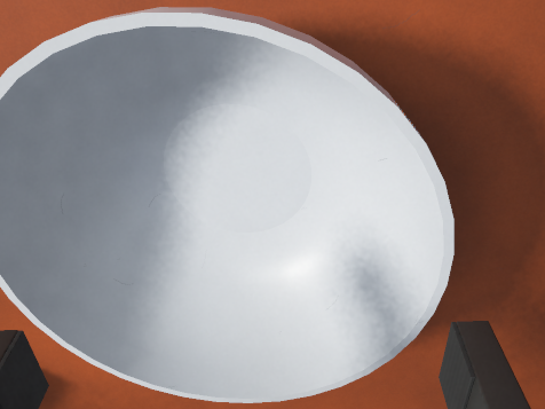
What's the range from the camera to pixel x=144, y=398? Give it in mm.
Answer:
305
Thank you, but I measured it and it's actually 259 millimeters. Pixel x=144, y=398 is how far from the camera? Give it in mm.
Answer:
259
